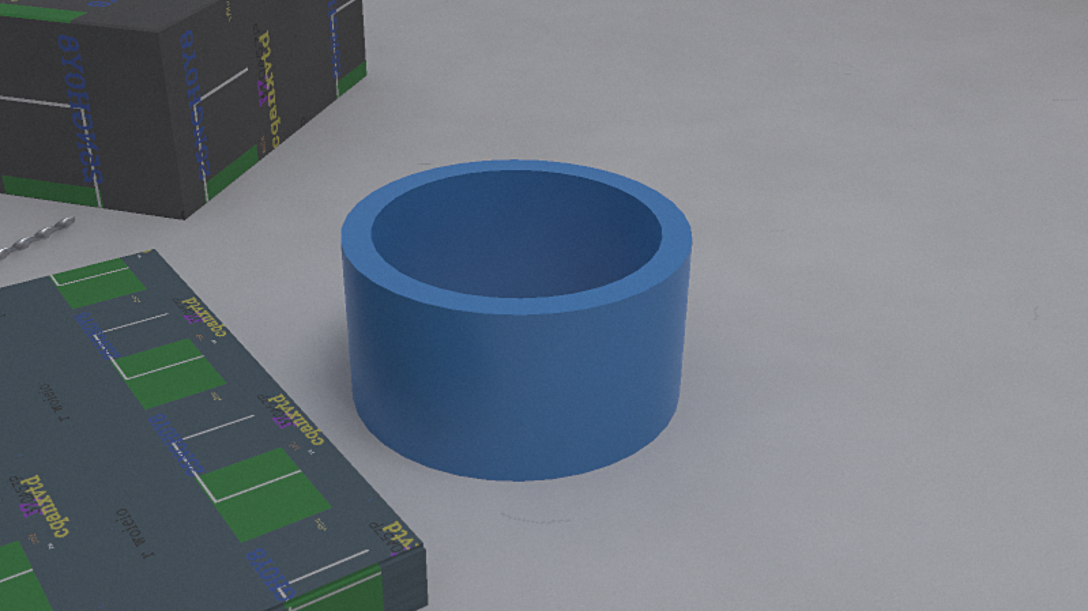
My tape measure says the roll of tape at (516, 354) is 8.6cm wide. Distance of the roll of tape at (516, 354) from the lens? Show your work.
Physical size ~ 8.6 cm (as stated)
Edge pixels: (347, 320), (685, 320)
Size in the image = 685 - 347 = 338 px
Focal length ~ 1220 px
Depth = focal length * physical size / size in the image = 1220 * 8.6 / 338 = 31.0 cm
